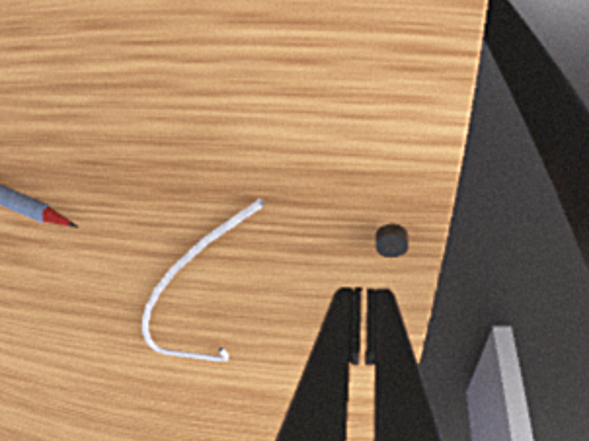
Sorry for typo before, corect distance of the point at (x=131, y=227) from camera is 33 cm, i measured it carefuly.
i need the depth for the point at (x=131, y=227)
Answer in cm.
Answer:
No need to estimate: it's 33 centimetres.
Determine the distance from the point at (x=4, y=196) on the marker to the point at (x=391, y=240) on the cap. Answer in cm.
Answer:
25.9 centimetres
